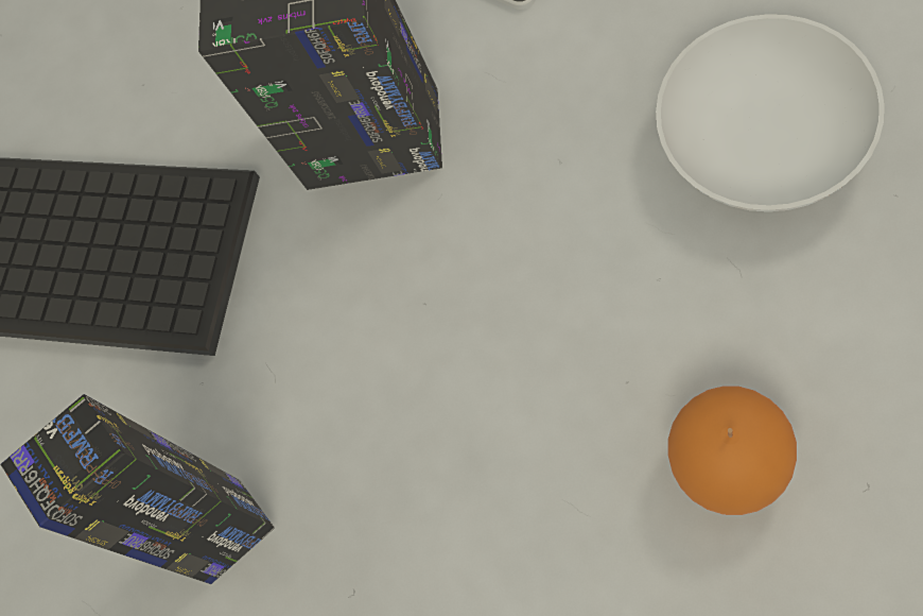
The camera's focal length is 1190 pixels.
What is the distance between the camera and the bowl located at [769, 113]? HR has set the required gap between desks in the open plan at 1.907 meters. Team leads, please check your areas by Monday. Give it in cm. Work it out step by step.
Real span ≈ 13.3 cm
Endpoints: (695, 186), (844, 37)
Span in pixels = sqrt((844 - 695)^2 + (186 - 37)^2) = 211 px
Depth = focal length * real span / span in pixels = 1190 * 13.3 / 211 = 75.0 cm
